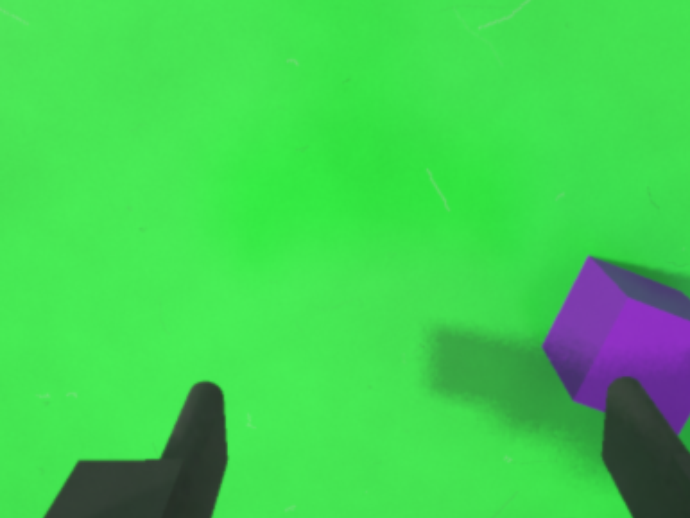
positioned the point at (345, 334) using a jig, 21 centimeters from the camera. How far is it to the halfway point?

10.5 centimeters

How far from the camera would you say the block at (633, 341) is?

18 centimeters

